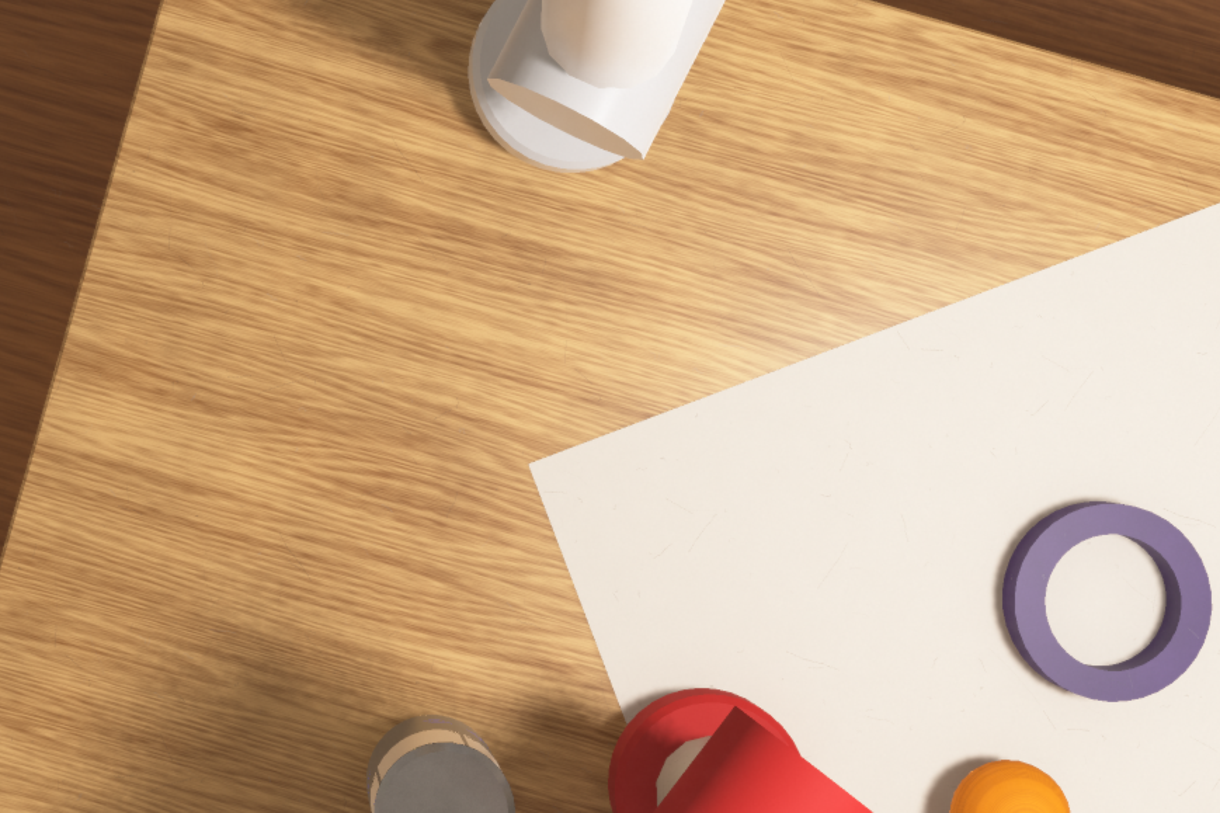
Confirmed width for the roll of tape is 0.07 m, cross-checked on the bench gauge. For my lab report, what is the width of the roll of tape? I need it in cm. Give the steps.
Physical size = 7.0 cm (from the question)
So the width is 7.0 cm.
